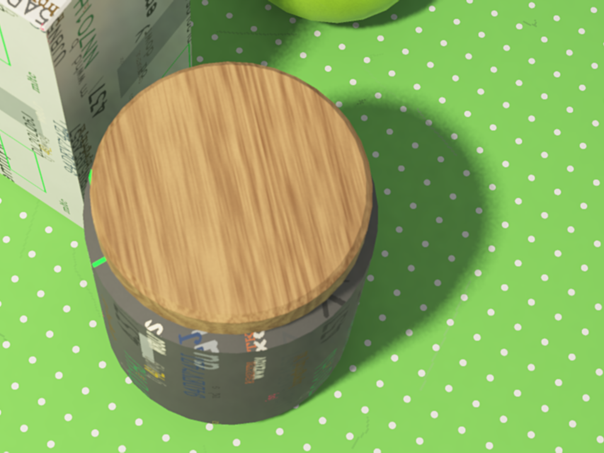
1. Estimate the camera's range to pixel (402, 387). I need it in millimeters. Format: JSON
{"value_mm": 533}
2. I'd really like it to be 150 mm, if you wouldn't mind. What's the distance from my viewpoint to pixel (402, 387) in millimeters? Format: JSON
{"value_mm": 533}
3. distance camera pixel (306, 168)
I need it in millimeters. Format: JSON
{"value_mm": 435}
